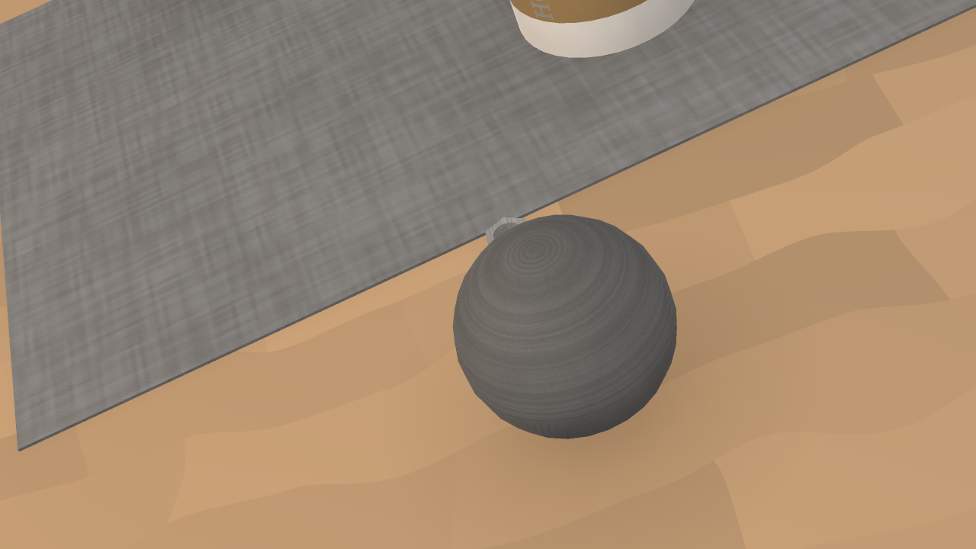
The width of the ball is 5.5 centimetres.
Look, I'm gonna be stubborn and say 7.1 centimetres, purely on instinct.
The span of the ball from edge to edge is 5.5 centimetres.
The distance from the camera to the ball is 32.3 centimetres.
